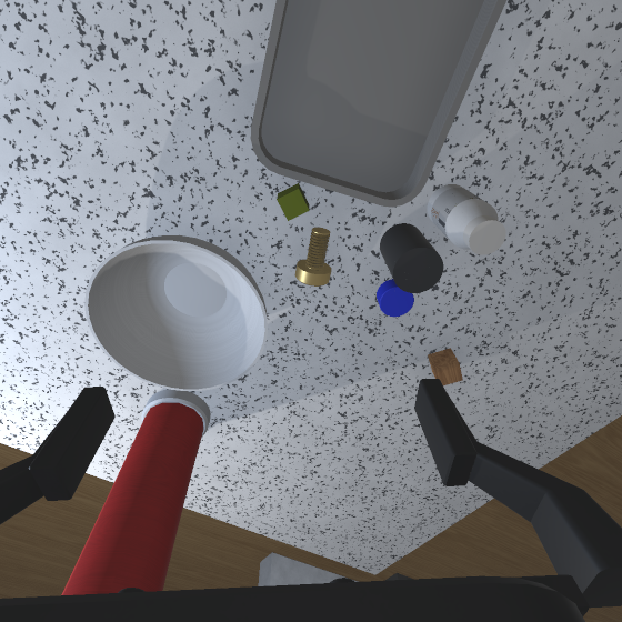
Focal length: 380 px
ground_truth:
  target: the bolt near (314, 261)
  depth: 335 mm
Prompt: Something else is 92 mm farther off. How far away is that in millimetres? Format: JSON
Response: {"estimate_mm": 427}

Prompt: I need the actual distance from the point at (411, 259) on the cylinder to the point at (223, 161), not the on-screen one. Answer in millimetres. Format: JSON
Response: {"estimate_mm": 173}

